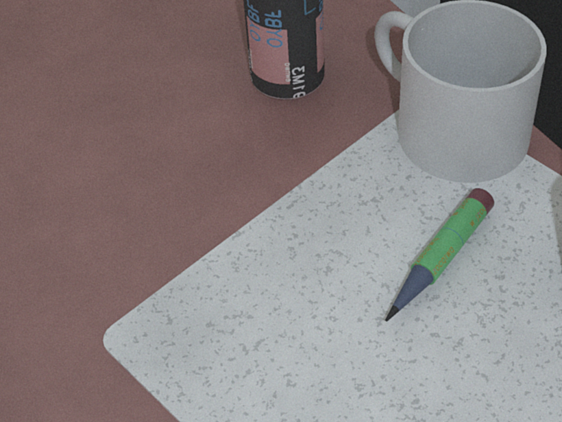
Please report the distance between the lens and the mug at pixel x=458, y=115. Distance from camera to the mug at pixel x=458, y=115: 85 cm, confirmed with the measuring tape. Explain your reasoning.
Distance from the camera = 85.0 cm, as given
There's nothing to calculate: the depth is 85.0 cm.
